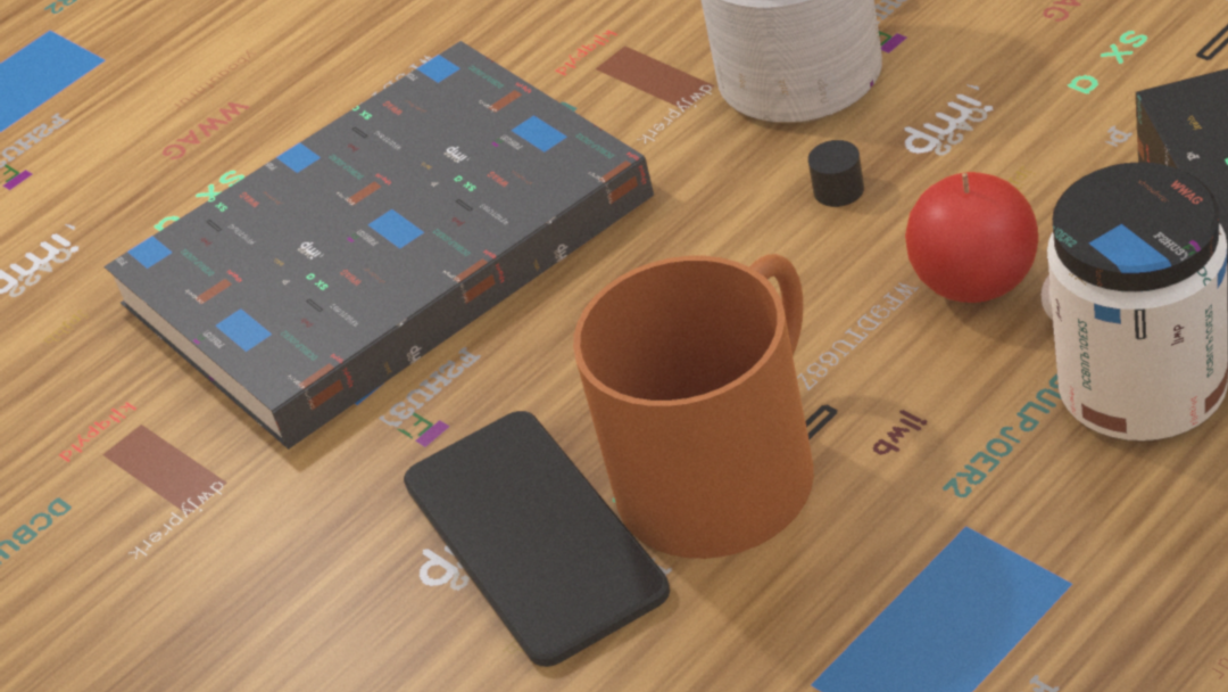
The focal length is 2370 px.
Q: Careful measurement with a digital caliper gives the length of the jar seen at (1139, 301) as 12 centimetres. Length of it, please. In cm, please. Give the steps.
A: Physical span = 12.0 cm (from the question)
So the length is 12.0 cm.
